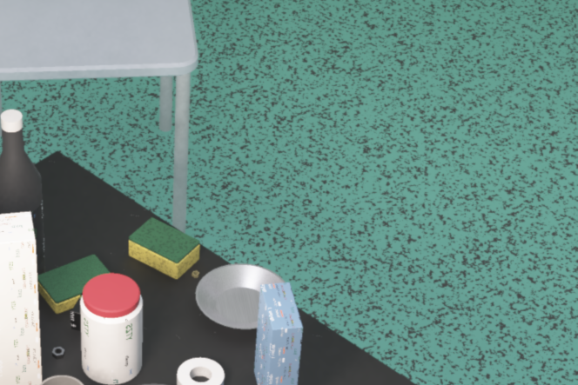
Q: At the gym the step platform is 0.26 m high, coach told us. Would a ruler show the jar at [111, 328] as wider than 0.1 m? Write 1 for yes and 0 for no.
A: 0
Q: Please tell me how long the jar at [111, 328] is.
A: Roughly 0.16 m.
